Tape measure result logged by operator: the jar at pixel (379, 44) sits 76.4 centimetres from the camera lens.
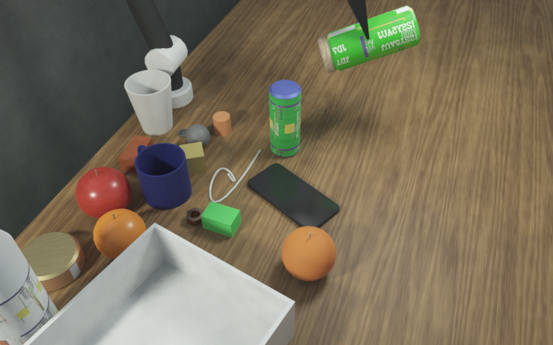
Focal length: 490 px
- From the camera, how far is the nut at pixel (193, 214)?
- Depth: 77.7 centimetres.
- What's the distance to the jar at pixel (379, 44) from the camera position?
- It's 76.4 centimetres, as stated.
